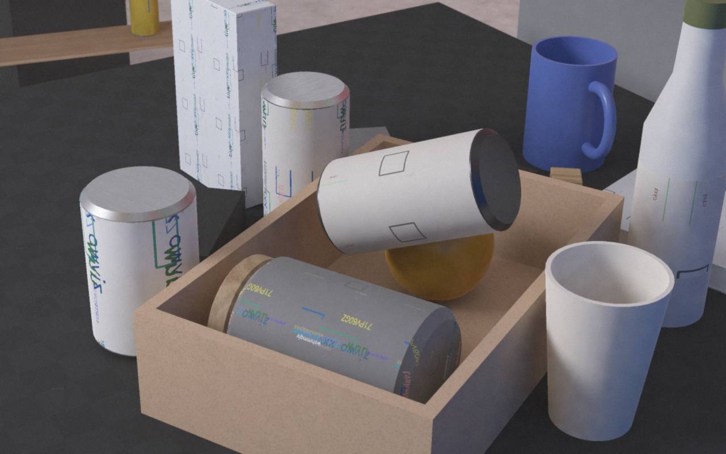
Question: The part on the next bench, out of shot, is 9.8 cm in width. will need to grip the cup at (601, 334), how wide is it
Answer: 6.4 cm

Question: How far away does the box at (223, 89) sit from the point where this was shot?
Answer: 97.7 cm

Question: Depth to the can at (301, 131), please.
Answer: 90.9 cm

